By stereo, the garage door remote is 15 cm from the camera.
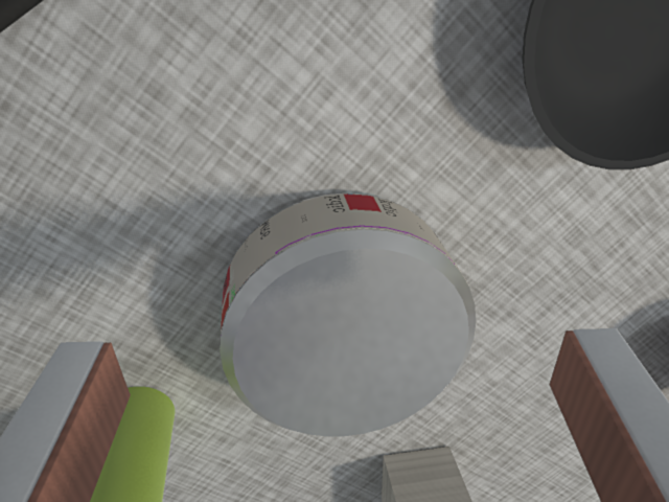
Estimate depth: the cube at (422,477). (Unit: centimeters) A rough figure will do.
roughly 24 cm
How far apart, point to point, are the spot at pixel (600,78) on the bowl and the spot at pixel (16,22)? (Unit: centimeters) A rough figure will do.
roughly 17 cm
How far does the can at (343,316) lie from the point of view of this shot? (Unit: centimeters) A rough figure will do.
roughly 16 cm
